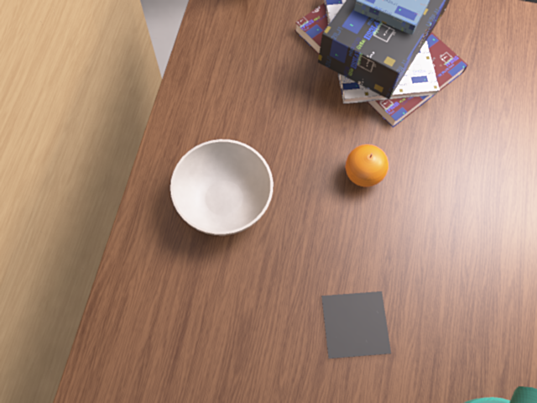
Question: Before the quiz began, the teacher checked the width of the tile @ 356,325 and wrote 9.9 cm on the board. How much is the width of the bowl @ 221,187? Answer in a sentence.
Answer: Width-wise, the bowl @ 221,187 comes in at 16.5 cm.

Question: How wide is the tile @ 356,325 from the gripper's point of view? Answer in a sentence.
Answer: For the tile @ 356,325, the width is 9.9 cm.

